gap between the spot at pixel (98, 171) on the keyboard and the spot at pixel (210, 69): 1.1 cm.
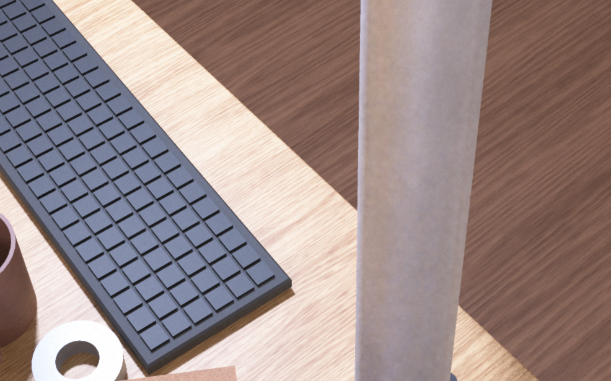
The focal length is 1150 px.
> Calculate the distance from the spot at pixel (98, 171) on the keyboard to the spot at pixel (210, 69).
1.1 cm can't be right. It looks like about 1.133m.
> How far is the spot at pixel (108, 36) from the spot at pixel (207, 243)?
0.26m.
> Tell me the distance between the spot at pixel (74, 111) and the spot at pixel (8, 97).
0.06m.
